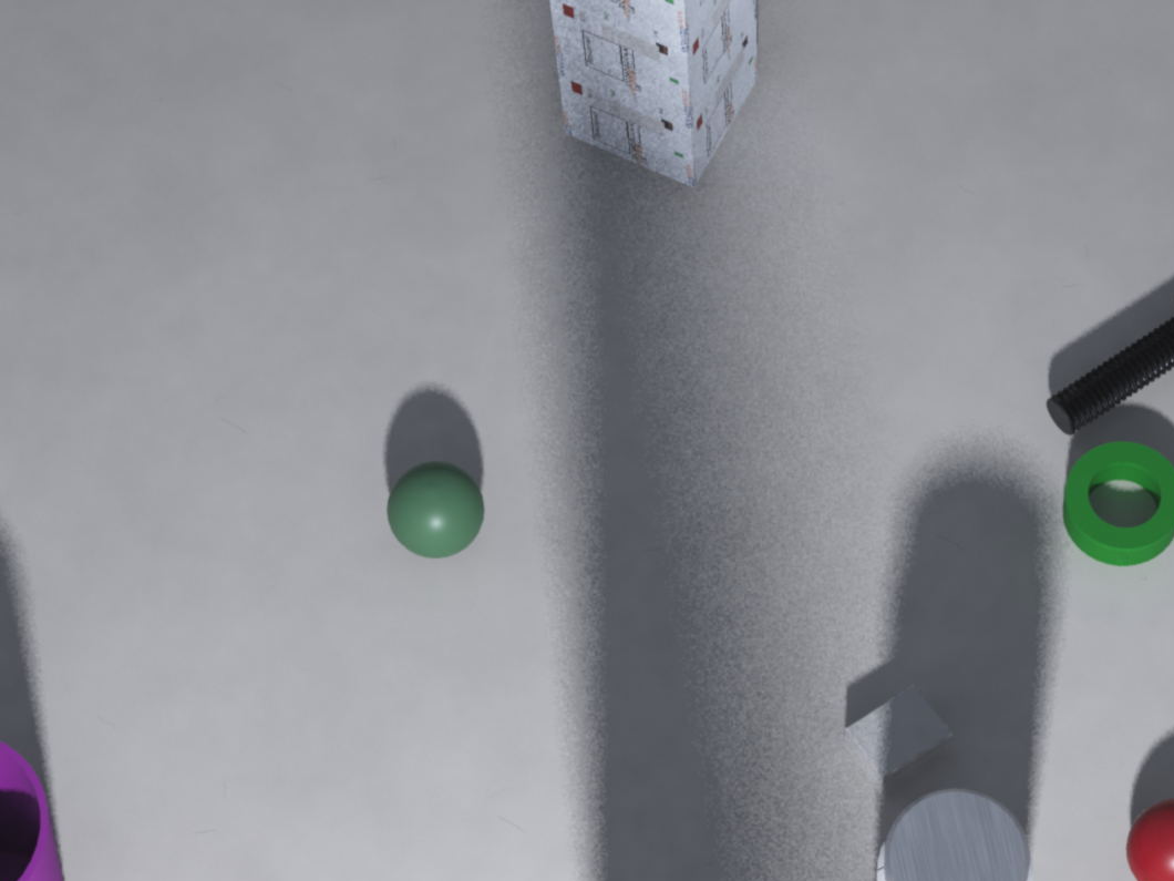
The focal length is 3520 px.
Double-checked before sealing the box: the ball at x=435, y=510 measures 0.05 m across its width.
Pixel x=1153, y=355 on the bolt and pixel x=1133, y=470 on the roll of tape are 0.06 m apart.
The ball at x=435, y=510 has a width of 0.05 m.
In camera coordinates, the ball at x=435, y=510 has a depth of 1.82 m.
